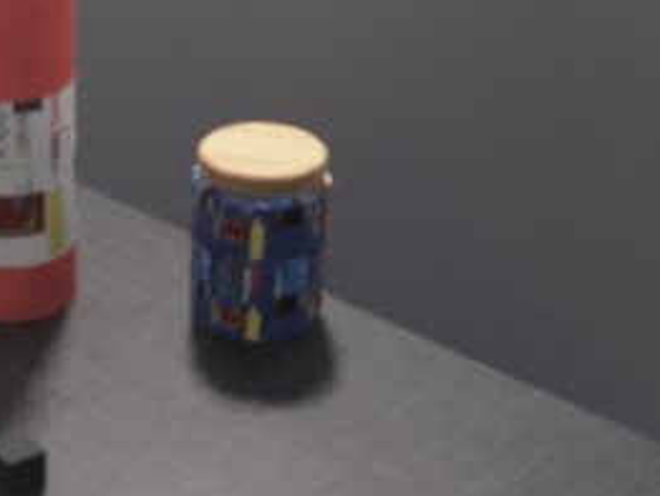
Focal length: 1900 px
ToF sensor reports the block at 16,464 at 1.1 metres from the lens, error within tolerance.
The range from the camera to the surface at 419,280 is 3.308 metres.
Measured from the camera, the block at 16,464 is 1.1 metres away.
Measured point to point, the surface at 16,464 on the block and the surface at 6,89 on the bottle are 0.254 metres apart.
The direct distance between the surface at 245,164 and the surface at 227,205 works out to 0.029 metres.
